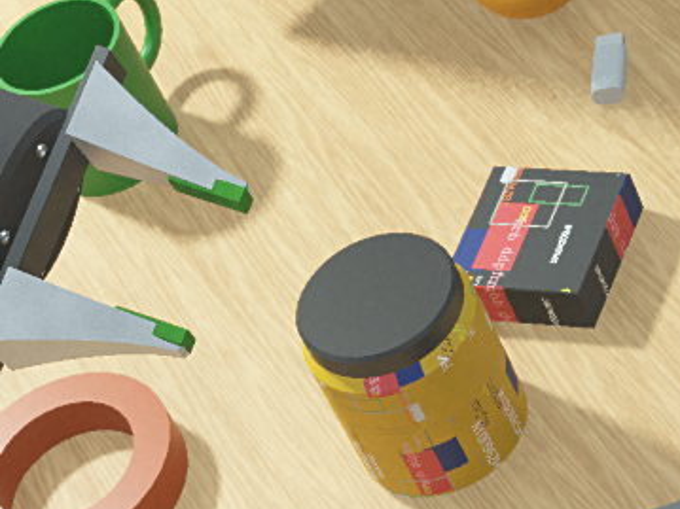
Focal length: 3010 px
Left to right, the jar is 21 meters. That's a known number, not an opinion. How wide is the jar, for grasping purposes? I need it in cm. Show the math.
21 meters can't be right, so I'll go by the picture.
Distance from the camera ≈ 140.3 cm
Edge pixels: (331, 408), (488, 321)
Size in the image = √((488 - 331)² + (408 - 321)²) = 179 px
True size = distance from the camera × size in the image / focal length = 140.3 × 179 / 3010 = 8.3 cm
